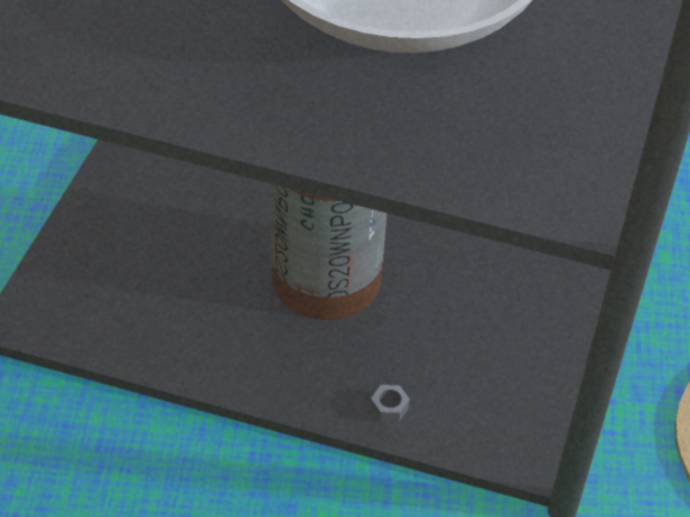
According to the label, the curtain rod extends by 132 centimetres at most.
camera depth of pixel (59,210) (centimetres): 62
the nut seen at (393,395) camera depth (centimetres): 56
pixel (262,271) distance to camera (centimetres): 60
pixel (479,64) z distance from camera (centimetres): 48
